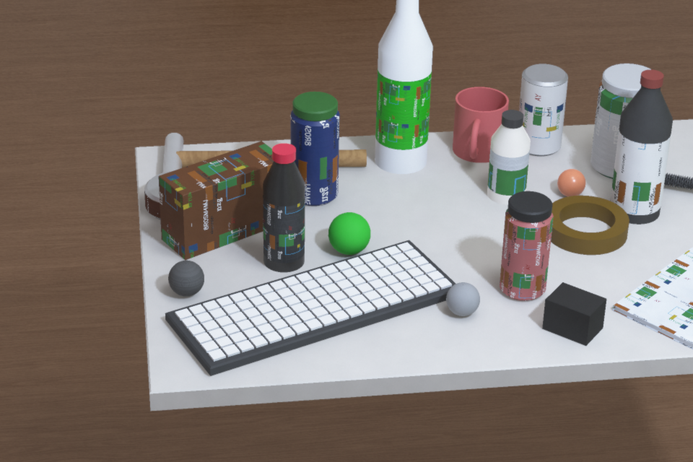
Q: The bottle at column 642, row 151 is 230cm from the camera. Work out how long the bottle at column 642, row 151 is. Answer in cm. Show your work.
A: Depth = 230.0 cm (your figure)
Edges: (632, 223), (653, 70)
Apparent span = √((653 - 632)² + (223 - 70)²) = 154 px
Focal length ≈ 1700 px
Physical span = depth × apparent span / focal length = 230.0 × 154 / 1700 = 20.8 cm
